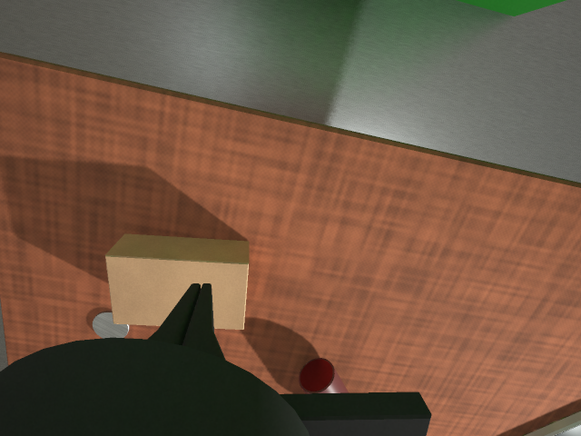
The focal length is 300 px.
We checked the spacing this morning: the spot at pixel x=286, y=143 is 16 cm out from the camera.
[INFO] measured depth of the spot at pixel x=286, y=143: 16 cm
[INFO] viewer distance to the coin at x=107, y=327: 19 cm
